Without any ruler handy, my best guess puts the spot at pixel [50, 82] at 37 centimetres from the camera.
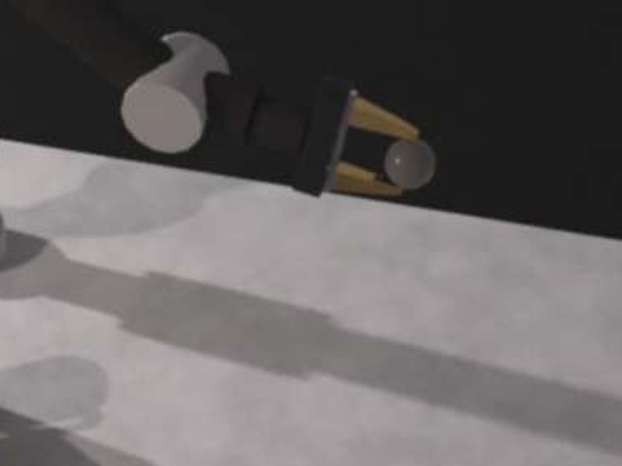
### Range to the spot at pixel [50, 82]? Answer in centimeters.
330 cm

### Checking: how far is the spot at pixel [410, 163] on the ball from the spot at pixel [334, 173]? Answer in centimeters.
7 cm

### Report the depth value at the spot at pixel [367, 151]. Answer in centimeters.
317 cm

